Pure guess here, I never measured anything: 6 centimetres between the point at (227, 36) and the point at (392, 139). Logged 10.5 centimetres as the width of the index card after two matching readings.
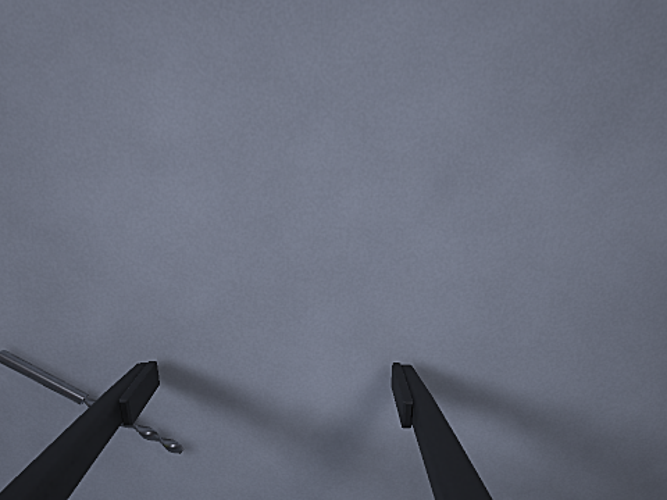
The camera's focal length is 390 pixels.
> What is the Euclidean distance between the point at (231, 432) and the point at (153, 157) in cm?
8.2
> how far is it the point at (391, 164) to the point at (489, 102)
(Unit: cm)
2.6
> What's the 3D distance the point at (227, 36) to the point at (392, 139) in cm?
4.3
